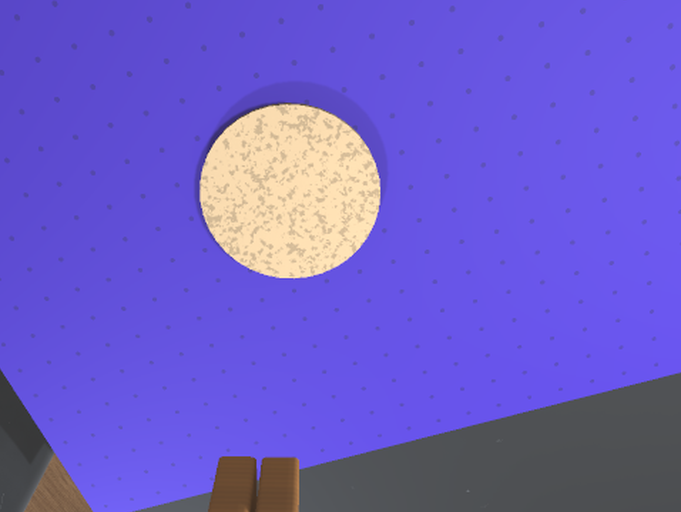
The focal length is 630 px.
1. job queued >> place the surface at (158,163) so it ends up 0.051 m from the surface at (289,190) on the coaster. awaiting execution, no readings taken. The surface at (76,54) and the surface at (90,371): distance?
0.165 m
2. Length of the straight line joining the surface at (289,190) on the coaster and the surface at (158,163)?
0.062 m
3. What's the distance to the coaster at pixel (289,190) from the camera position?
0.296 m
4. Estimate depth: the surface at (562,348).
0.345 m
